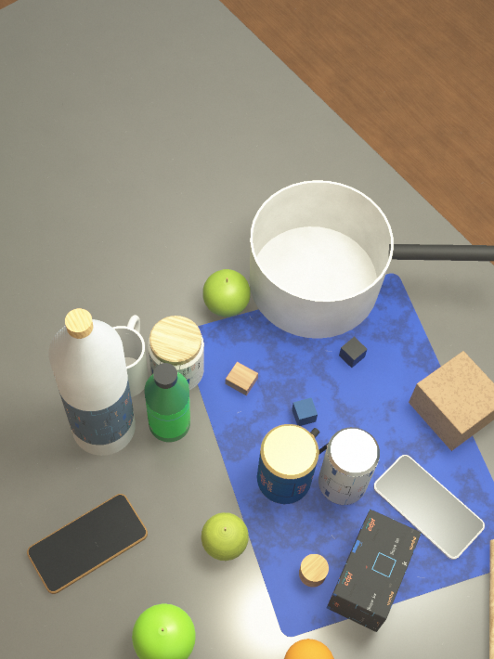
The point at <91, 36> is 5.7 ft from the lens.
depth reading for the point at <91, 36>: 5.7 ft
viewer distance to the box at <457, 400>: 4.5 ft
